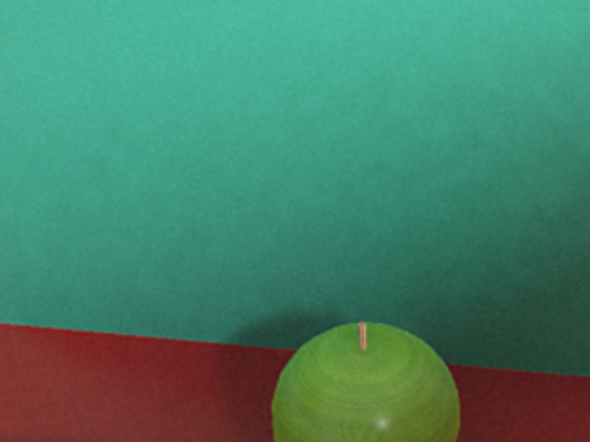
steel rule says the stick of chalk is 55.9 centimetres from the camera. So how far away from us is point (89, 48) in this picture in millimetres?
approximately 1148mm
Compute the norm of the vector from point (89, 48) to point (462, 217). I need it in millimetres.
approximately 144mm
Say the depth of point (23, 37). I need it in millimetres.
approximately 1150mm
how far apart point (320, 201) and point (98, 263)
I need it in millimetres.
approximately 92mm
